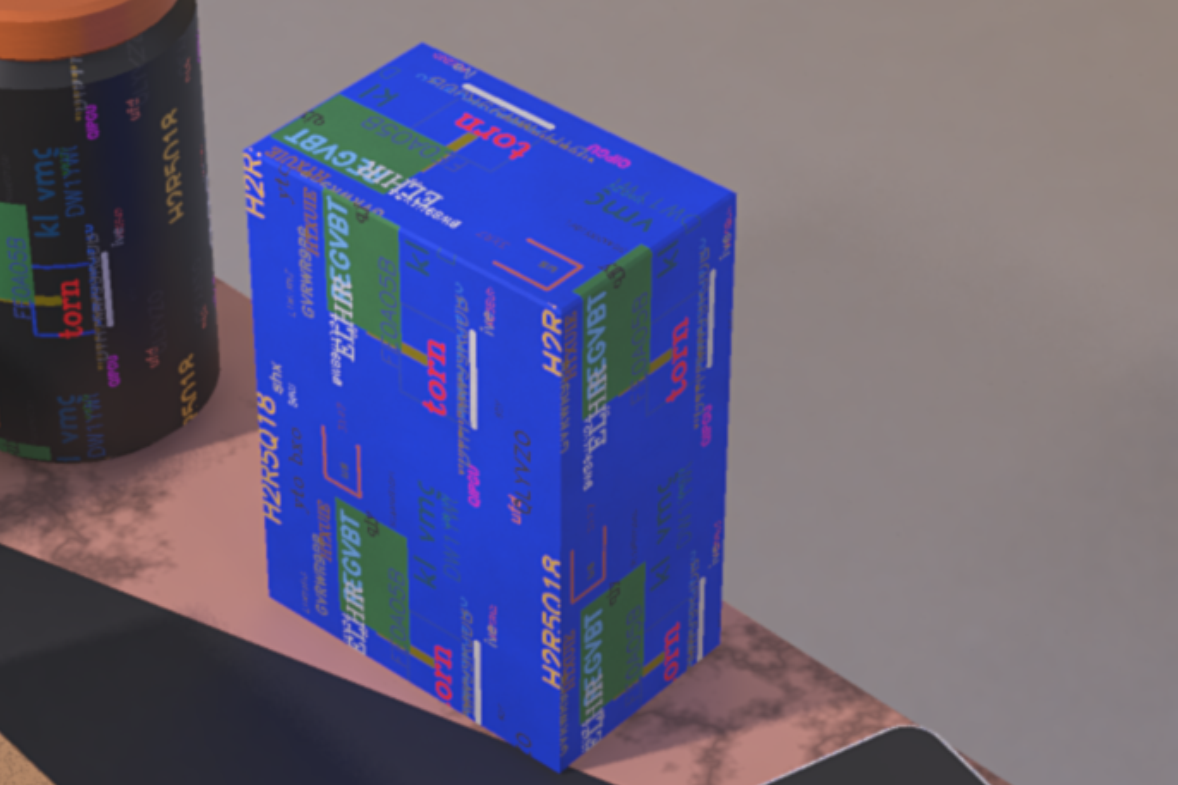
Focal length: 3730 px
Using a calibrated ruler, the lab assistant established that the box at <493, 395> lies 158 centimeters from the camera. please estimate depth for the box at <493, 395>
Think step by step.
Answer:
Depth ≈ 158.0 cm, as given
Answer: 158.0 cm
